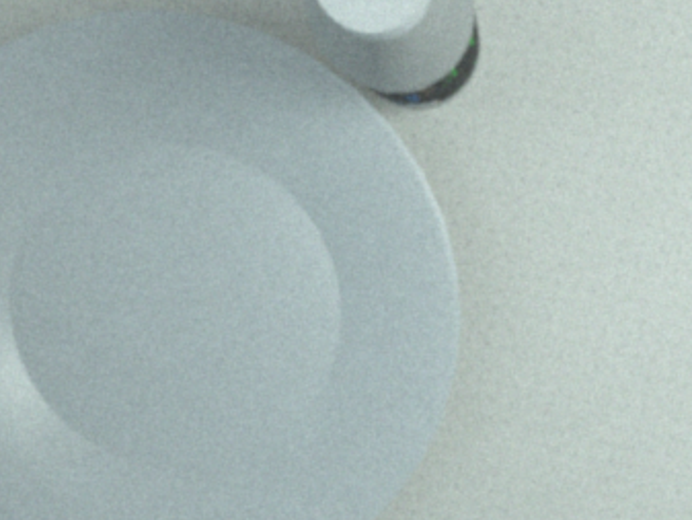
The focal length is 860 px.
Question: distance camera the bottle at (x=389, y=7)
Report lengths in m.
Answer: 0.227

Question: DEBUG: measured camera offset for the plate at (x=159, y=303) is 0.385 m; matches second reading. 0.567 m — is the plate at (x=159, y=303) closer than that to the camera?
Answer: yep

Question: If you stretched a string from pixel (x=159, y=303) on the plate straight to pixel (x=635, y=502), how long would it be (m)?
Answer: 0.222

